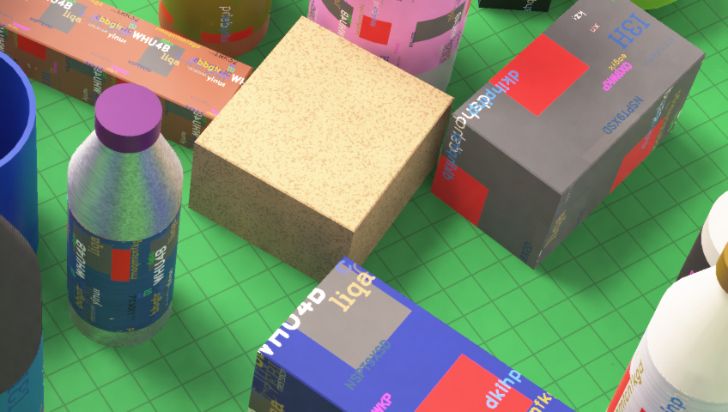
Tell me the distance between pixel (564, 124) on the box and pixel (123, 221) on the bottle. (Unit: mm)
approx. 254 millimetres

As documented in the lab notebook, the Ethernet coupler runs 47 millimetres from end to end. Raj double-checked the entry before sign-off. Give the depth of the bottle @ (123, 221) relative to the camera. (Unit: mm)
approx. 860 millimetres

